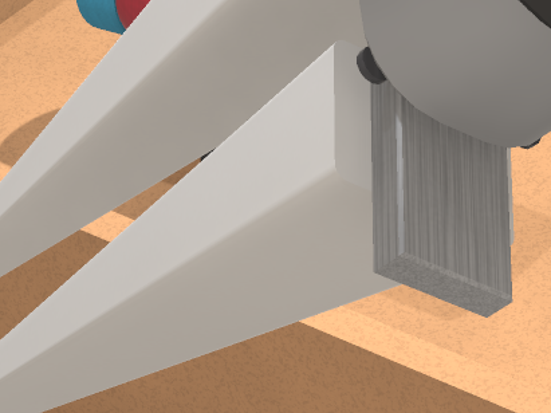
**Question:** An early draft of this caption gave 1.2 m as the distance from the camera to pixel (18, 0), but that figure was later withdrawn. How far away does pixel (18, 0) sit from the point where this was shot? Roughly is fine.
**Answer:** 1.09 m

